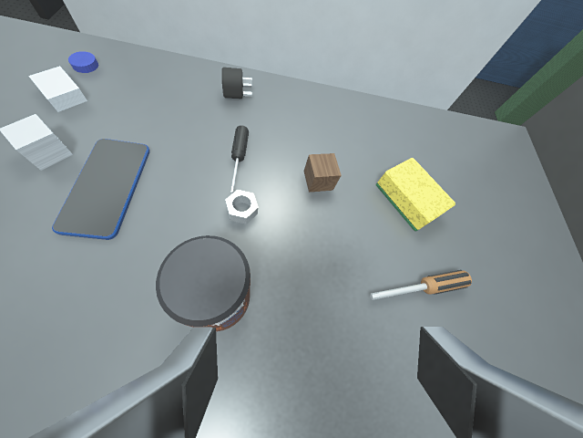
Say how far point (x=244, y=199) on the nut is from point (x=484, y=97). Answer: 232.2 centimetres
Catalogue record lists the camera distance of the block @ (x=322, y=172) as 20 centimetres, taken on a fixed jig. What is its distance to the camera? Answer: 20 centimetres
